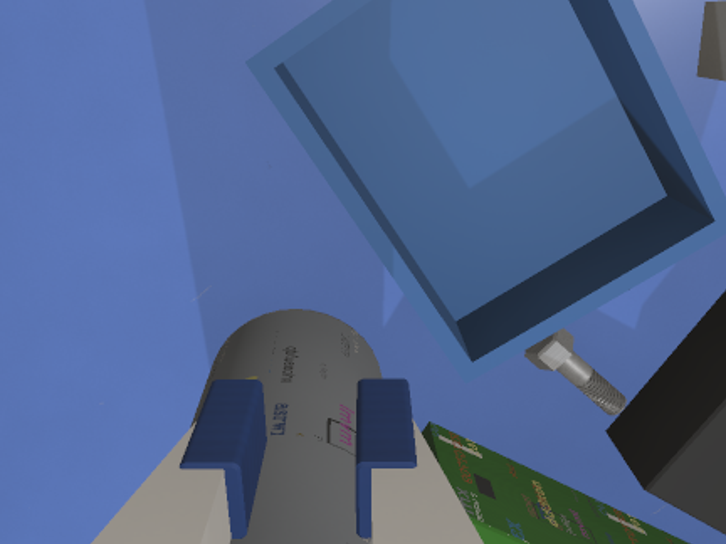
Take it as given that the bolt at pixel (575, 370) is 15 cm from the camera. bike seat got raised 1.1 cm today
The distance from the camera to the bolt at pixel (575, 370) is 15 cm.
